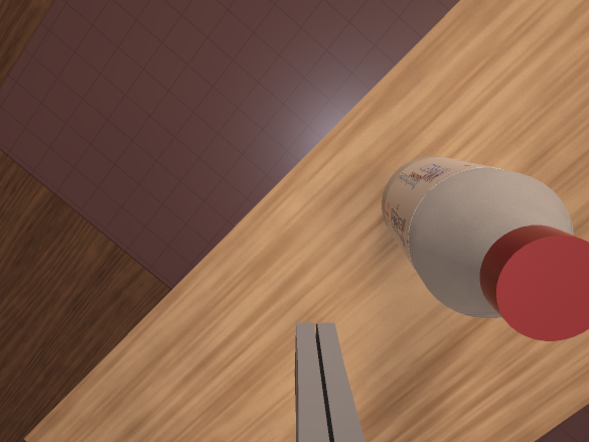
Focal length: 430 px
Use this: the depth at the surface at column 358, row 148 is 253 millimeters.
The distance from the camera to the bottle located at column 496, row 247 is 125 millimeters.
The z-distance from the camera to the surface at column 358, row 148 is 253 millimeters.
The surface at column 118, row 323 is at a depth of 1208 millimeters.
